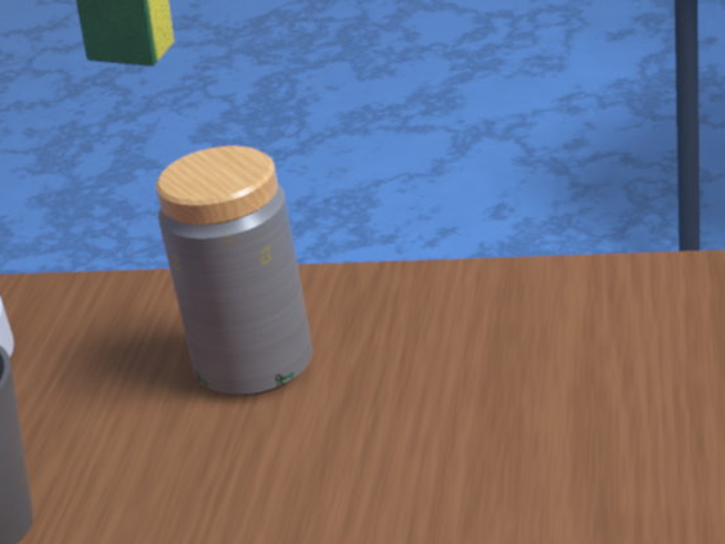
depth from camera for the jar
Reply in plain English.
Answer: The z-distance from the camera to the jar is 756 mm.
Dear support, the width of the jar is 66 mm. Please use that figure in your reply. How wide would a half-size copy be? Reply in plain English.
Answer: That comes to 33 mm.
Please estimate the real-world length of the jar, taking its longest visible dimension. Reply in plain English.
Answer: The overall length of the jar works out to 135 mm.
